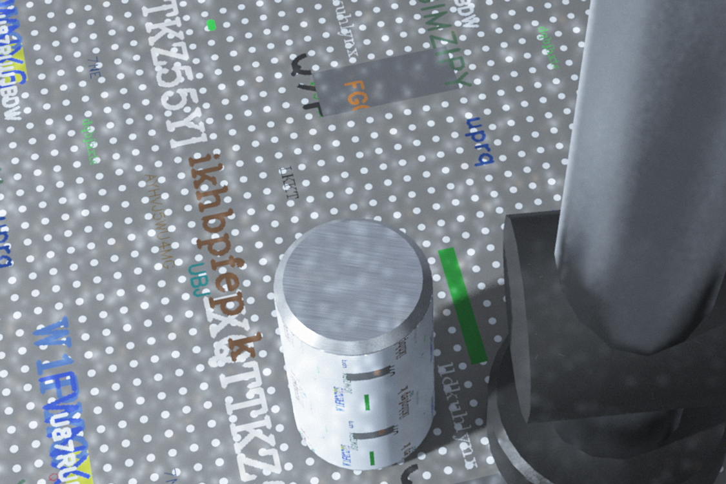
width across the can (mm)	64
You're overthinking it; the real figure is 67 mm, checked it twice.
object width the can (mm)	67
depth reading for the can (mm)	722
